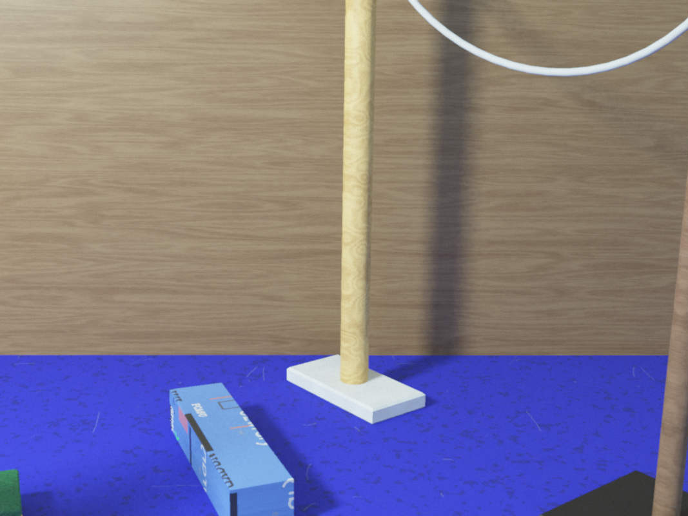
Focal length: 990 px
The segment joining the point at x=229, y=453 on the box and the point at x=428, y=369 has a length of 31.6 cm.
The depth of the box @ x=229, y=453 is 71.8 cm.
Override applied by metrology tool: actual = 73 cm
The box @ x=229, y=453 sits 73 cm from the camera.
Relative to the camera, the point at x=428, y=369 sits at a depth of 100.2 cm.
